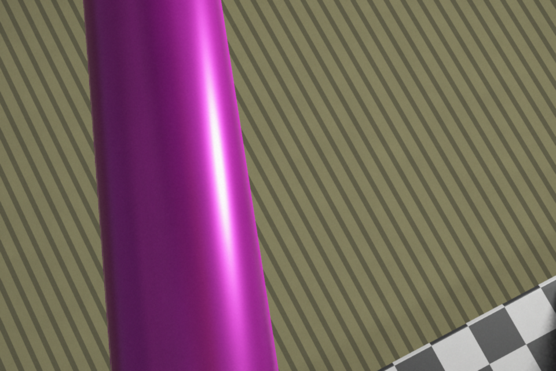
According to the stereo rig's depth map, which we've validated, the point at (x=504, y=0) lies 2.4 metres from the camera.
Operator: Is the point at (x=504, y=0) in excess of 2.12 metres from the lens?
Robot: Yes.
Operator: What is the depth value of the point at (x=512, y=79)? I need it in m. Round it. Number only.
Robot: 2.35
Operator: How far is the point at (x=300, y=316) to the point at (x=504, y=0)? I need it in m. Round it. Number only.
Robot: 0.86
